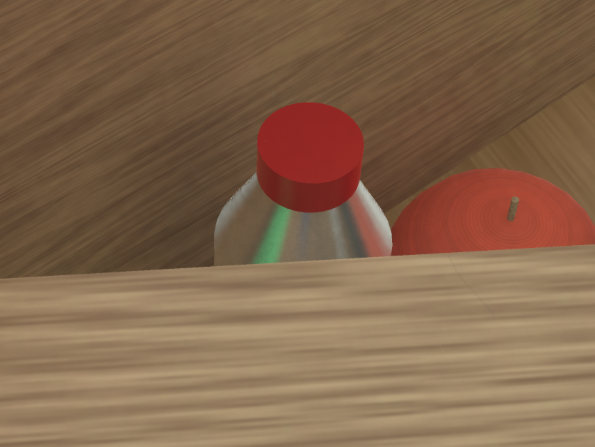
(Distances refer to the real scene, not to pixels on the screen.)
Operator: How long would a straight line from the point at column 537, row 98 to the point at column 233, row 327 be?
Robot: 41 cm
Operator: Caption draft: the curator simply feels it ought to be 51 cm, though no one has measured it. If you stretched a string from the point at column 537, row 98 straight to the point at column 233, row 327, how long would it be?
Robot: 41 cm
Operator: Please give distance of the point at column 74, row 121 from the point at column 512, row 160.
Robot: 25 cm
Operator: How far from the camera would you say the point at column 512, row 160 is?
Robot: 60 cm
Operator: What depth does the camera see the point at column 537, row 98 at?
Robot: 61 cm
